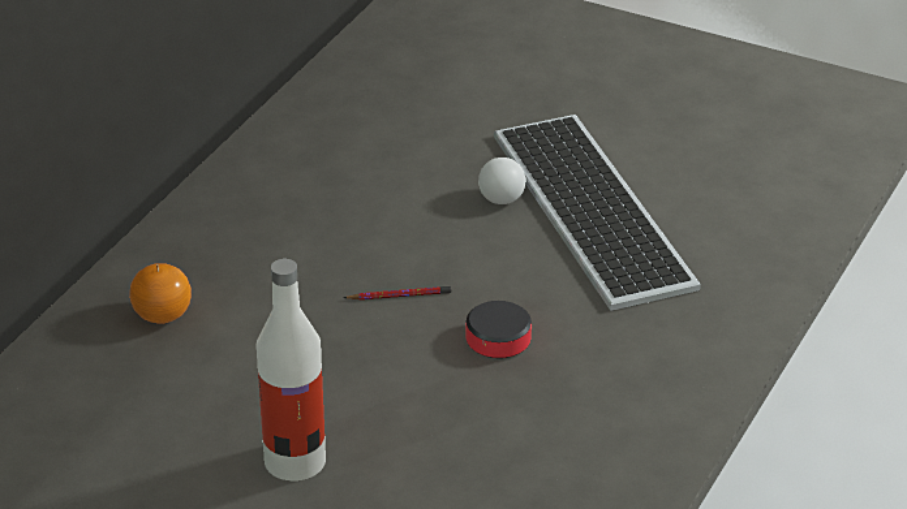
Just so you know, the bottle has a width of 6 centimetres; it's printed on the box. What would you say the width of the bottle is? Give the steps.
True span = 6.0 cm (given)
There's nothing to calculate: the width is 6.0 cm.
